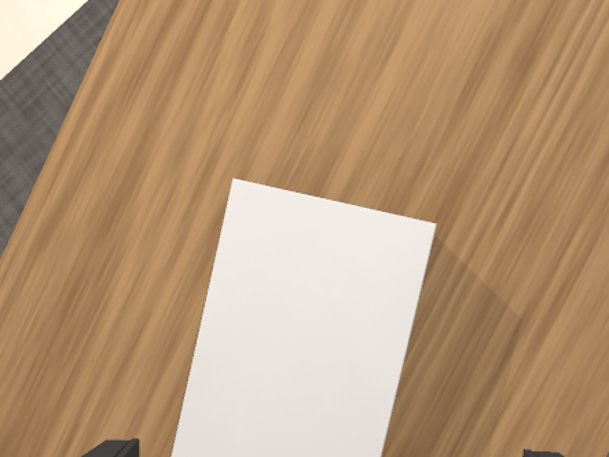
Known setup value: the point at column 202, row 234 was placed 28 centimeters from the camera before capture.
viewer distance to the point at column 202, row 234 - 28 centimeters
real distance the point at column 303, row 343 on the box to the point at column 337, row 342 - 1.8 centimeters
